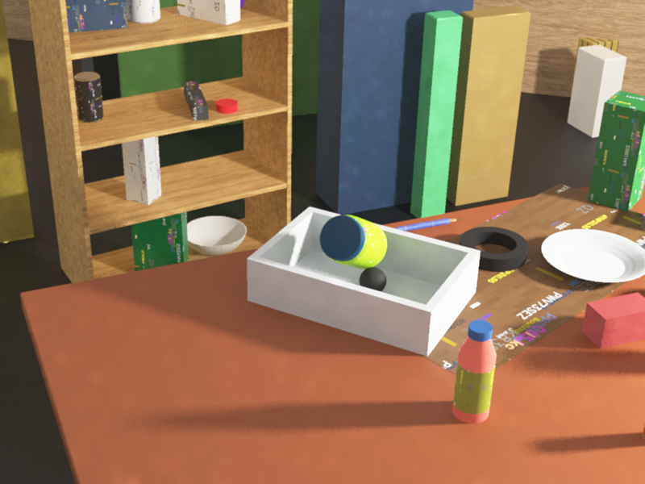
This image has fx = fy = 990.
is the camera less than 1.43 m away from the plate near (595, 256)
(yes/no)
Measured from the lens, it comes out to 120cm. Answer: Yes
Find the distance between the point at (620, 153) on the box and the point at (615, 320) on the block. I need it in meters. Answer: 0.34
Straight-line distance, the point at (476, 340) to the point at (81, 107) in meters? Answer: 1.19
